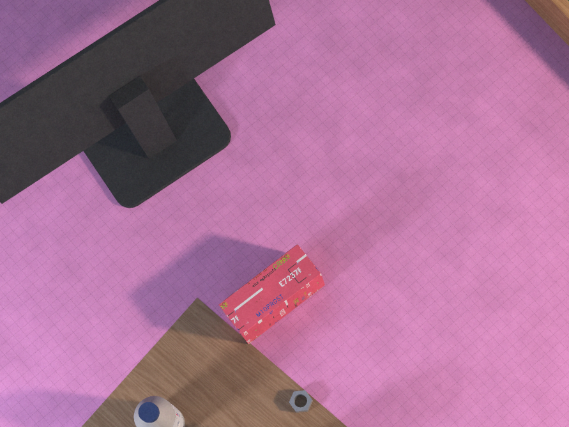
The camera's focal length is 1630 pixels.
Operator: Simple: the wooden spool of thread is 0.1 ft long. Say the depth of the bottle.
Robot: 8.1 ft
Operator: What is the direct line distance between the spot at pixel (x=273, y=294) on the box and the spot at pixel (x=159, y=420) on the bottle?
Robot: 0.9 ft
